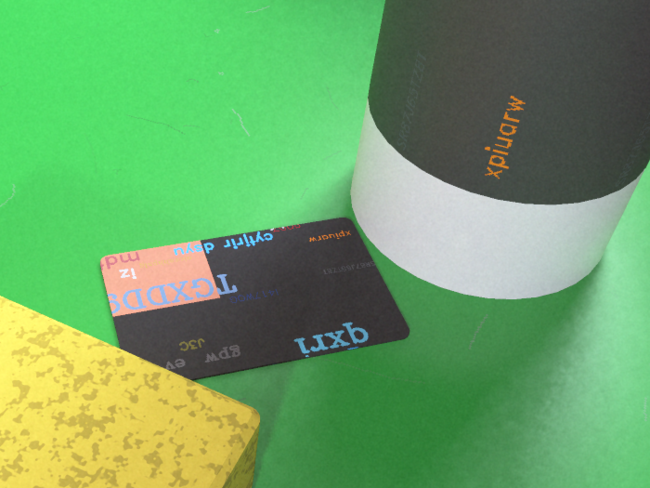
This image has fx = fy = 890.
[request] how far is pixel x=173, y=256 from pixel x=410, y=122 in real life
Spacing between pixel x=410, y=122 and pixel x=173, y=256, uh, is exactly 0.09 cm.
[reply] I think there's been a mix-up: it looks like 0.09m, not 0.09 cm.
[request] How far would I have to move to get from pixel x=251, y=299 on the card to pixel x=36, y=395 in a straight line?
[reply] approximately 0.09m
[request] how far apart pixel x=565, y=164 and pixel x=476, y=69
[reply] approximately 0.04m
